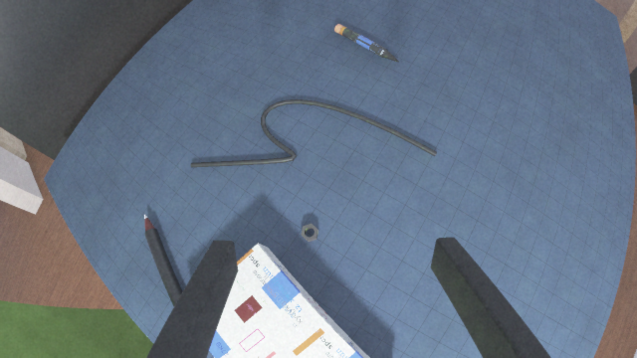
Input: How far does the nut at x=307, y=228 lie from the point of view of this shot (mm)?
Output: Approximately 238mm.
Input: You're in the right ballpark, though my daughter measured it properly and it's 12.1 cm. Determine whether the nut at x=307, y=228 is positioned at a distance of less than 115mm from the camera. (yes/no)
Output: No.
